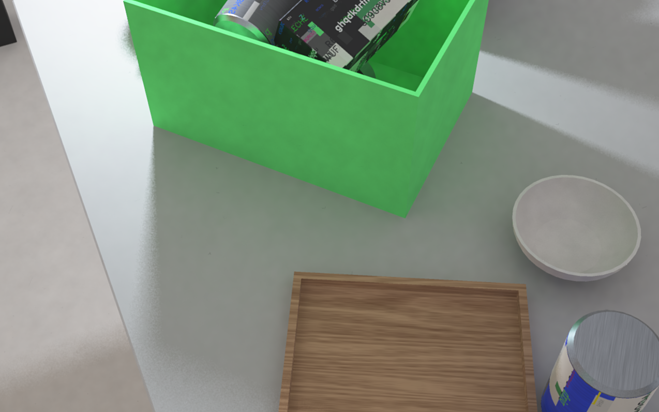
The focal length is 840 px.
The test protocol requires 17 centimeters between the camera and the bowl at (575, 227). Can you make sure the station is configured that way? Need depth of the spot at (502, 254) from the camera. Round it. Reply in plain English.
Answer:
I'd estimate 82 centimeters.
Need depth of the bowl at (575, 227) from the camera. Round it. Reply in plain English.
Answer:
Close to 83 centimeters.
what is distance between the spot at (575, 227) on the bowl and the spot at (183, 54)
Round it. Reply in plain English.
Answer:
About 42 centimeters, straight-line.
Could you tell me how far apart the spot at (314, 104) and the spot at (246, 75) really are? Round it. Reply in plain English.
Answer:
roughly 7 centimeters
